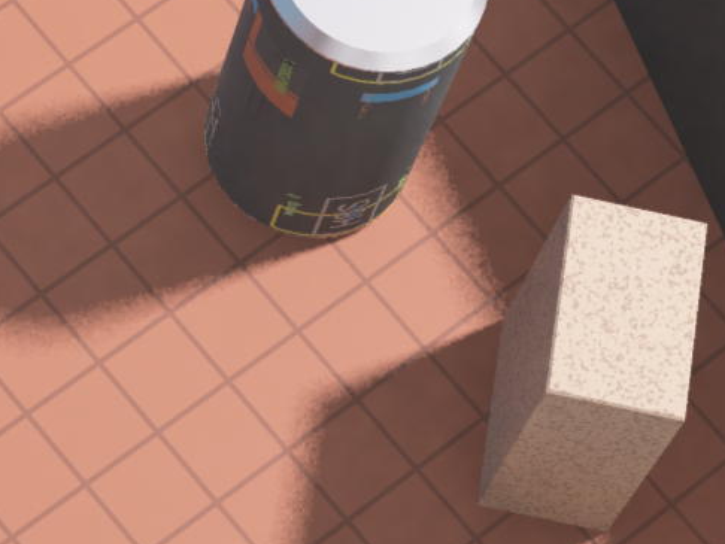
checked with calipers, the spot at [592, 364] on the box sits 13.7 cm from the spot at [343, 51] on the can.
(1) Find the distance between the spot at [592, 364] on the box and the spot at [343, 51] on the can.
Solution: 13.7 cm.
